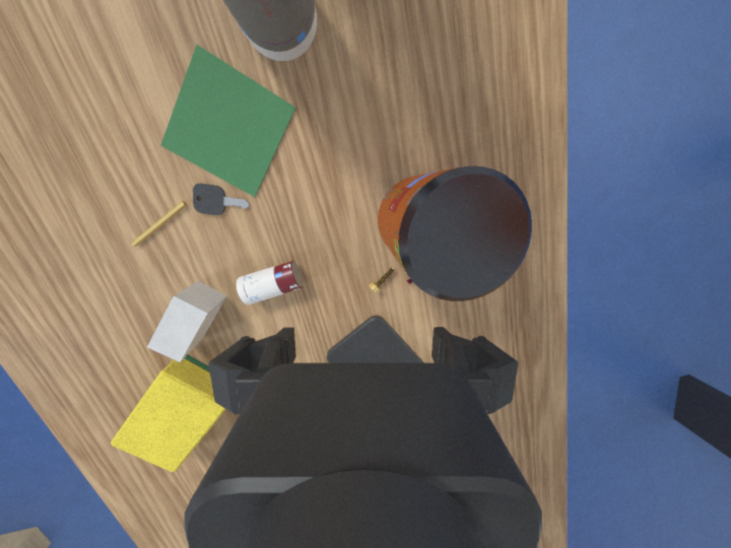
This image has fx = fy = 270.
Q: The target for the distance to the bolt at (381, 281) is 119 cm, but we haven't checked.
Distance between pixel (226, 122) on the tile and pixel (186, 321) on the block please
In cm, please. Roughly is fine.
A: Approximately 16 cm
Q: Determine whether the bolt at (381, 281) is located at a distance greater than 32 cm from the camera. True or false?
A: False
